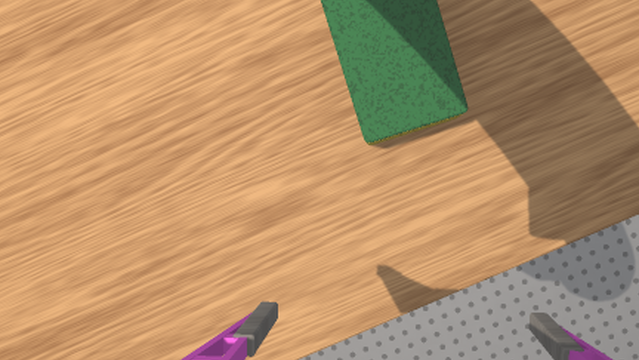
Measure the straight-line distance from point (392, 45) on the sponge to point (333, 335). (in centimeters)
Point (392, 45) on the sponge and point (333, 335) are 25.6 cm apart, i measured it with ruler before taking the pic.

25.6

